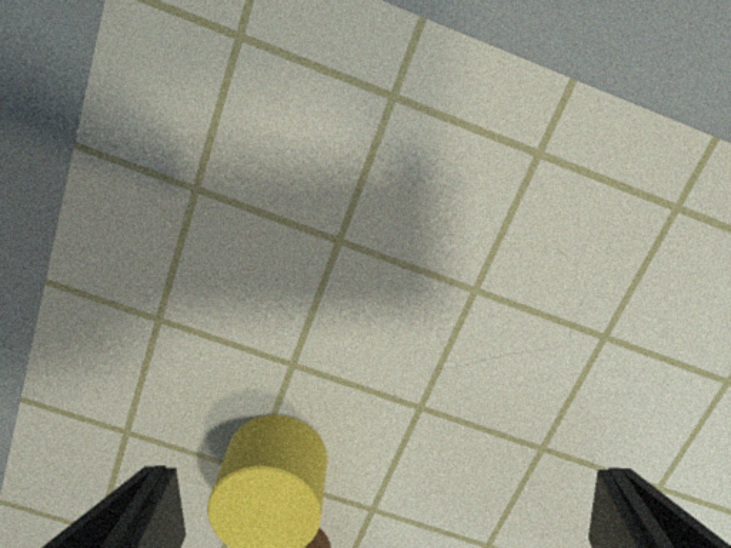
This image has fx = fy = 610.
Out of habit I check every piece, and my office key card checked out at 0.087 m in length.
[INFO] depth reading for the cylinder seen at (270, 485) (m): 0.19
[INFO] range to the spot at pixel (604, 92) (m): 0.179
